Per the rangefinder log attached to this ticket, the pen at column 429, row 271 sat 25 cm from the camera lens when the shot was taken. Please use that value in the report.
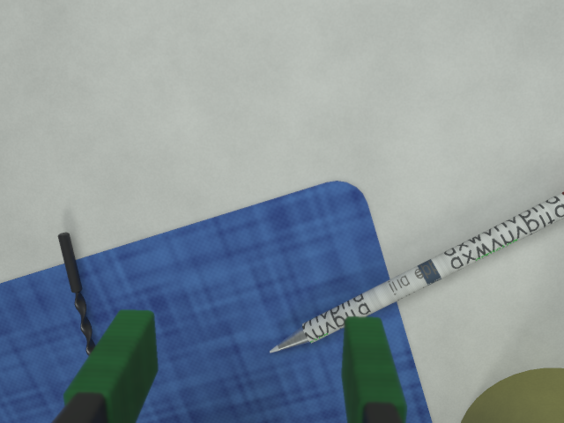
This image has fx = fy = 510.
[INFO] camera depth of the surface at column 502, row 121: 24 cm
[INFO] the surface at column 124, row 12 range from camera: 23 cm
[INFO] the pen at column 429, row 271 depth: 25 cm
